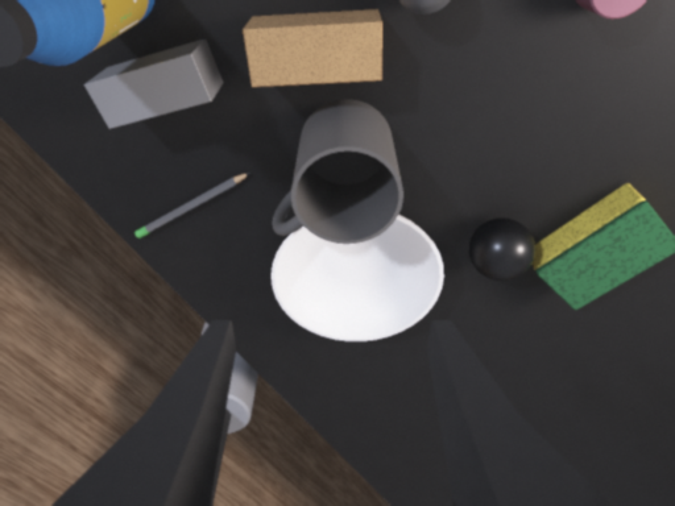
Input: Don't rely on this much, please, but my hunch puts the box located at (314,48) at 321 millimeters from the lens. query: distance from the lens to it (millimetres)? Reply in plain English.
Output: Along the camera's viewing axis, the box located at (314,48) is 318 millimeters out.
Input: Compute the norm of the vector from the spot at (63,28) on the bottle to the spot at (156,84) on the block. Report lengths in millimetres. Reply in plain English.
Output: A string stretched from the spot at (63,28) on the bottle to the spot at (156,84) on the block would measure 95 millimeters.
